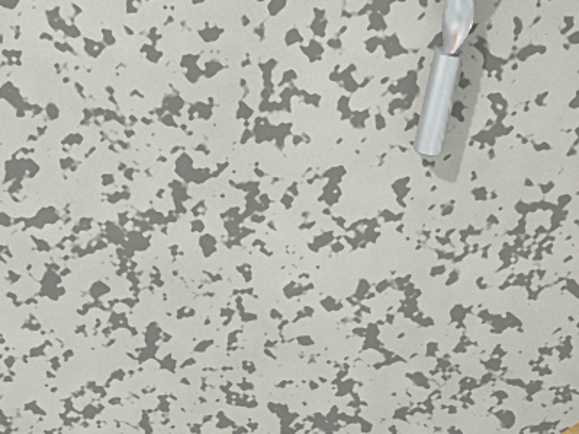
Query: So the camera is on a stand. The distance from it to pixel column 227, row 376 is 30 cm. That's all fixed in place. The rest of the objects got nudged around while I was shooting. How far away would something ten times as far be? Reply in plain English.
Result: Going by the figure you gave, it's 300 cm.
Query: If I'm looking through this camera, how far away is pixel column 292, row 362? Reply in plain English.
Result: The camera is 29.9 cm from pixel column 292, row 362.
